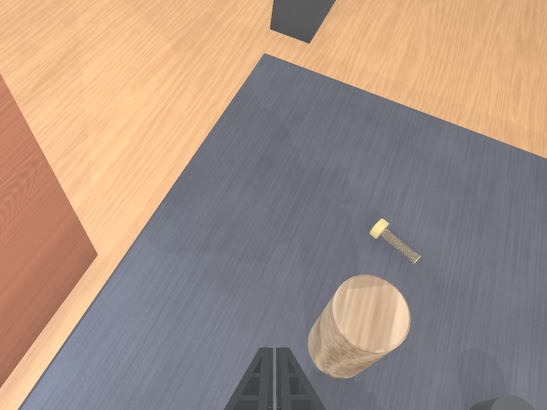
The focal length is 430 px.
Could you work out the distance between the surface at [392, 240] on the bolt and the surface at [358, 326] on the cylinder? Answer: 0.088 m
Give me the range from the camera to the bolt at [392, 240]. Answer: 0.236 m
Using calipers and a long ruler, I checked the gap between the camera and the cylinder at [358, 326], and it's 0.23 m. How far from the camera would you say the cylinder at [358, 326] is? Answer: 0.23 m
